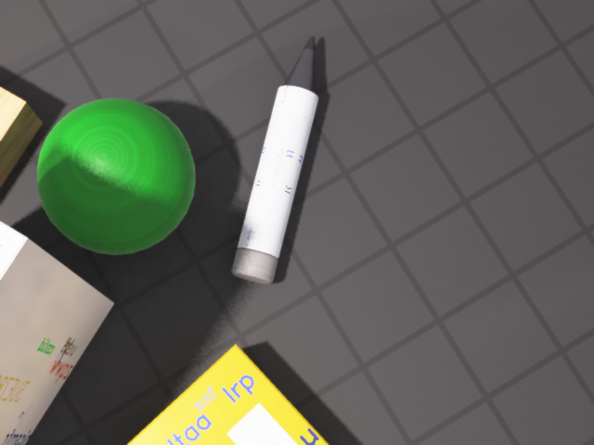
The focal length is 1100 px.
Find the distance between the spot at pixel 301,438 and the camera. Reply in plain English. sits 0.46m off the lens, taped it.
You said it's 0.46m.

